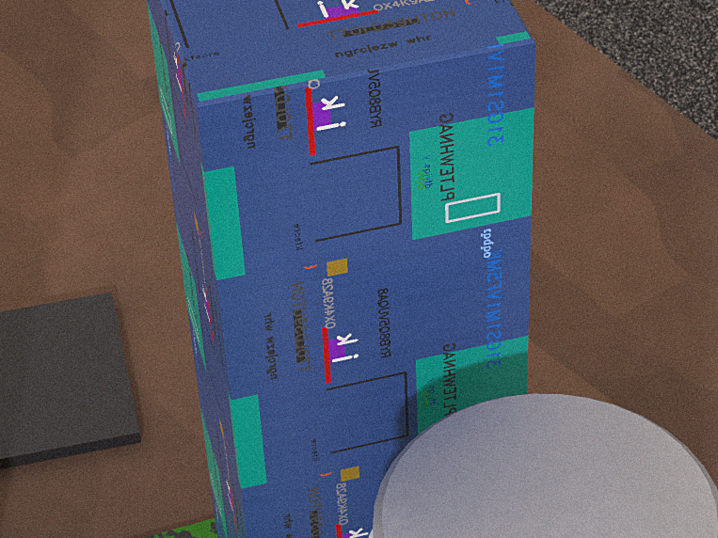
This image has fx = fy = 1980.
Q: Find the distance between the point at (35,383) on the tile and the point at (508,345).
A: Straight line: 0.221 meters.
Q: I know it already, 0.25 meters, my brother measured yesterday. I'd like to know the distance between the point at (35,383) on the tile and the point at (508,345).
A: It comes to 0.25 meters.
